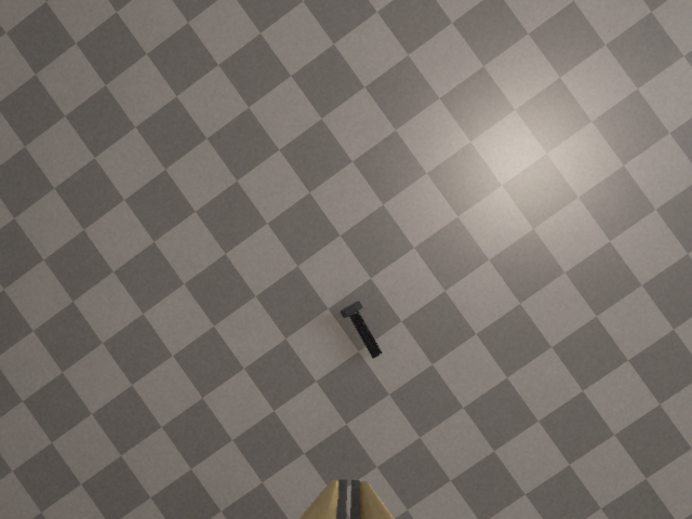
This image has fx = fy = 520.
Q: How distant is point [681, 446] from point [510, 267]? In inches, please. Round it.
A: Approx. 5 inches.
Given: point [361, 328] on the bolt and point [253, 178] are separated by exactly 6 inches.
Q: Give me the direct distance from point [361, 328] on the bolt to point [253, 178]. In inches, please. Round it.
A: 6 inches.
